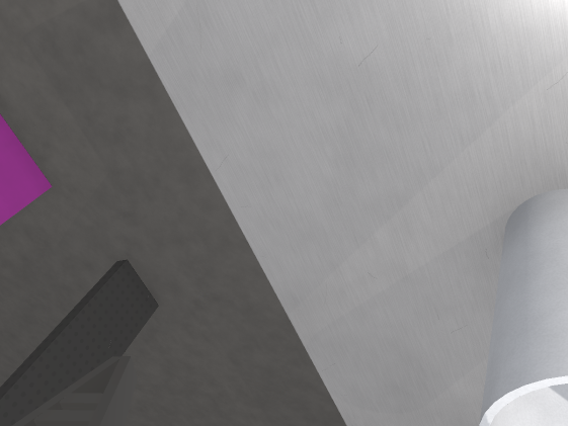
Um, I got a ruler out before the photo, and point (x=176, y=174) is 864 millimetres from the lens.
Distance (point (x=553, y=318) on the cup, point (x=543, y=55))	79 millimetres
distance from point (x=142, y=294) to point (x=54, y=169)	318 millimetres
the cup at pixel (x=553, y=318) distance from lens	116 millimetres
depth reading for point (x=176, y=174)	864 millimetres
